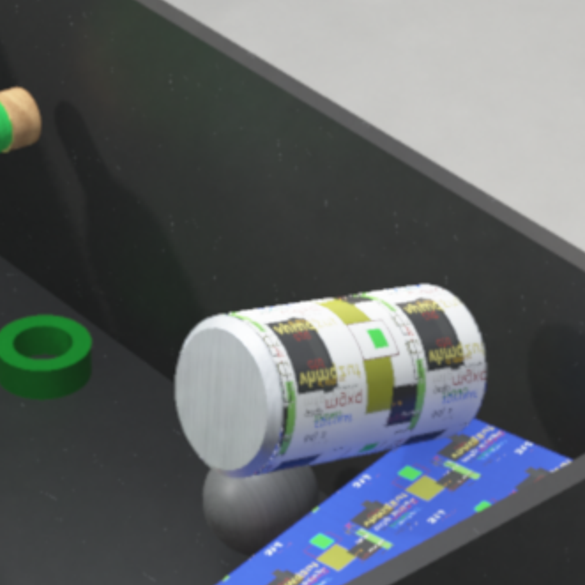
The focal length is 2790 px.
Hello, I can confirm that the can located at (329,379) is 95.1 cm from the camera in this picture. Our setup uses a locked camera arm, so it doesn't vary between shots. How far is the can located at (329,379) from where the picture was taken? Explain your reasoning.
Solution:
Distance from the camera = 95.1 cm, as given
No estimate is needed, so the answer is 95.1 cm.
